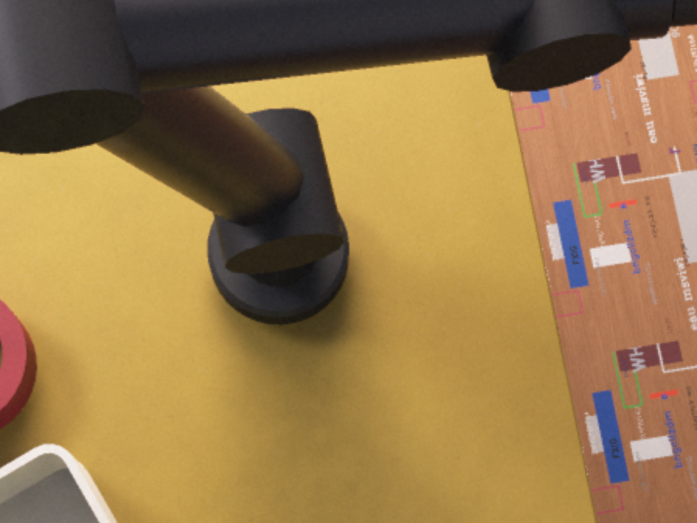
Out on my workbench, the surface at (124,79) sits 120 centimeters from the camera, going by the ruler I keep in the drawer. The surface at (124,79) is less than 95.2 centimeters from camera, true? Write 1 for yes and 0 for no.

0

